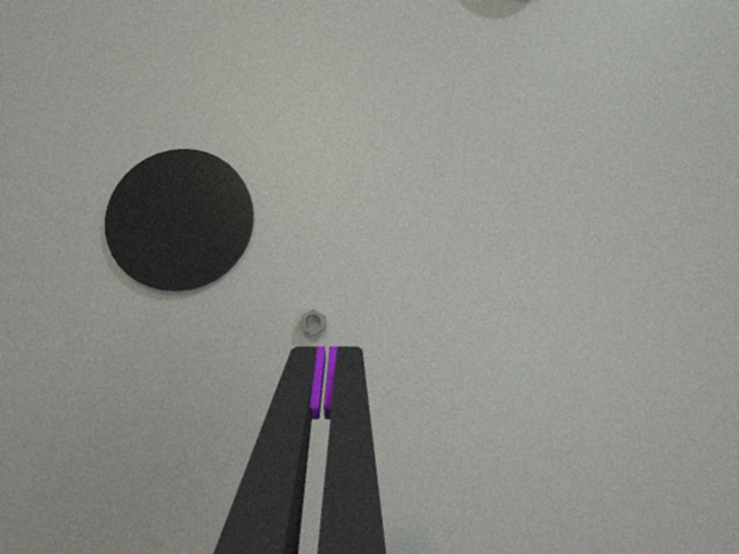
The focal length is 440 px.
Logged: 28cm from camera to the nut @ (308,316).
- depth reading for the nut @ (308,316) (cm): 28
